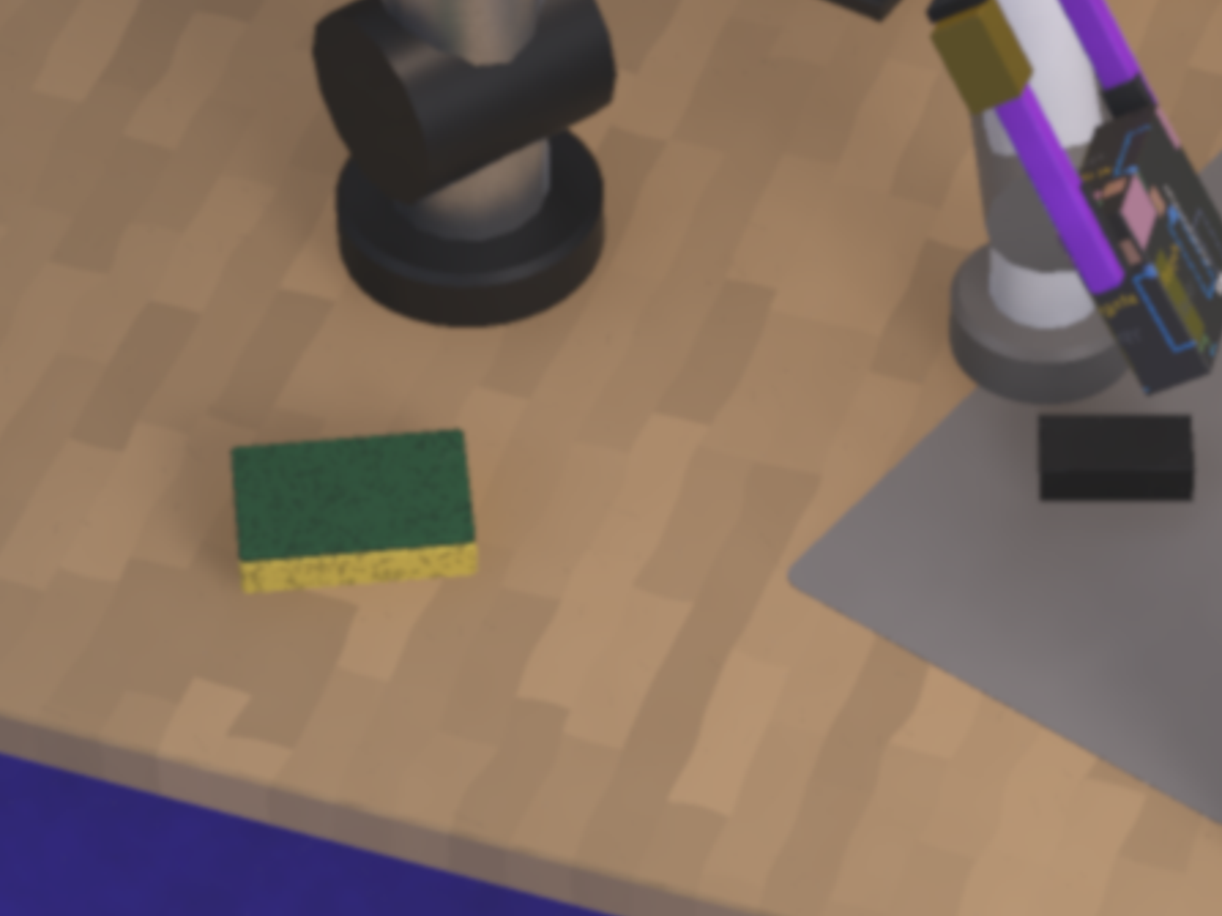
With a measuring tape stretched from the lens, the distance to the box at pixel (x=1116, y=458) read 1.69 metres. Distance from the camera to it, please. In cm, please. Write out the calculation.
Distance = 169.0 cm (from the question)
There's nothing to calculate: the depth is 169.0 cm.
